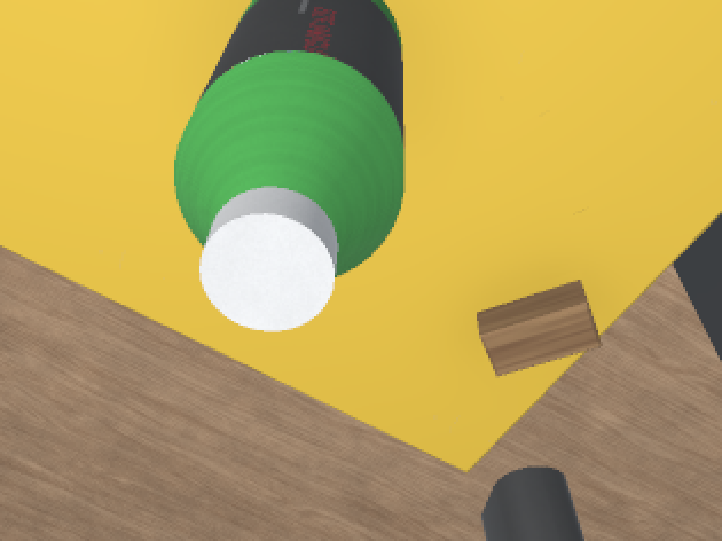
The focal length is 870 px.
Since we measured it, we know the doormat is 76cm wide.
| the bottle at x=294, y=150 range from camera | 20.5cm |
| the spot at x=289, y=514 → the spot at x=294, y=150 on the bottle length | 123.5cm |
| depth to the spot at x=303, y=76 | 21.5cm |
